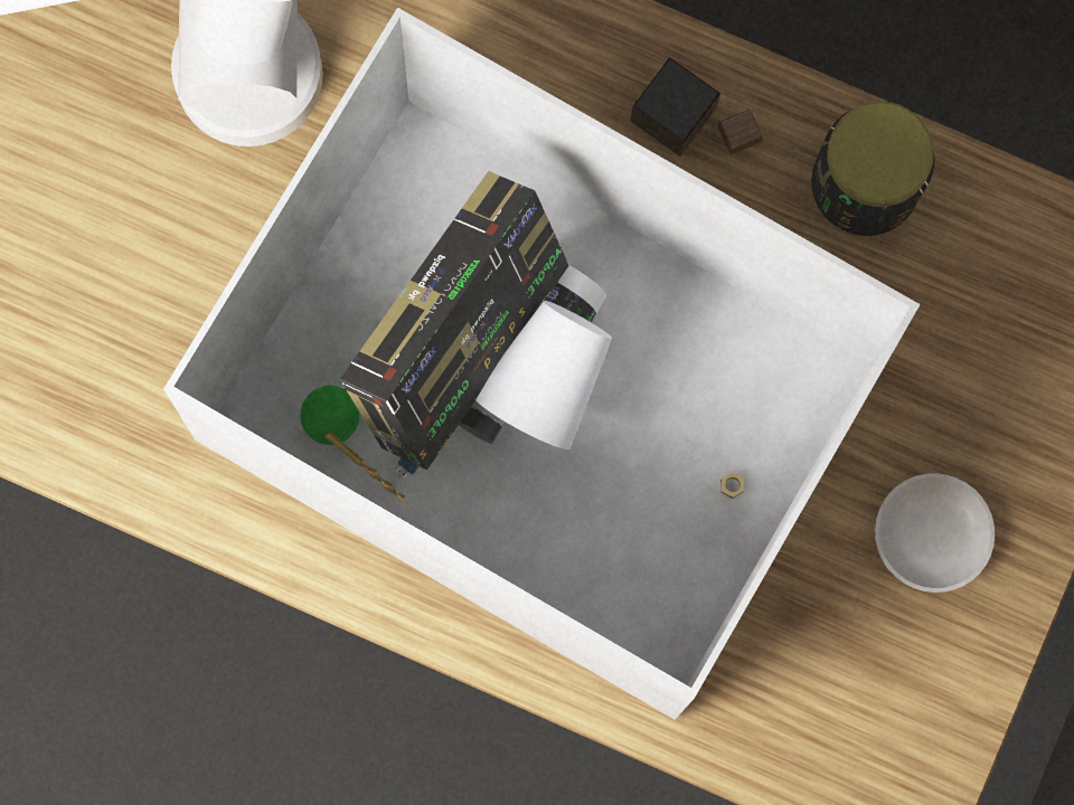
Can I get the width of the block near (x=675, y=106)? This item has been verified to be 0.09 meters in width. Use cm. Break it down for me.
Actual span = 9.0 cm, as given
No estimate is needed, so the answer is 9.0 cm.
